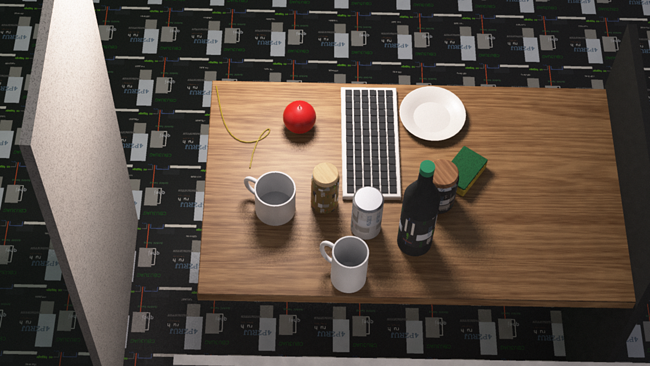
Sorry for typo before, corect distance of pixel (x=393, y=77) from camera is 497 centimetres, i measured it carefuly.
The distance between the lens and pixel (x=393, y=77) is 497 centimetres.
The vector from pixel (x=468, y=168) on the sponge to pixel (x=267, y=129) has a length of 62 centimetres.
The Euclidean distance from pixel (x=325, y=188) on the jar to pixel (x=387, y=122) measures 39 centimetres.
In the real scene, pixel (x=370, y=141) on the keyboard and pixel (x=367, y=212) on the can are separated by 36 centimetres, point to point.
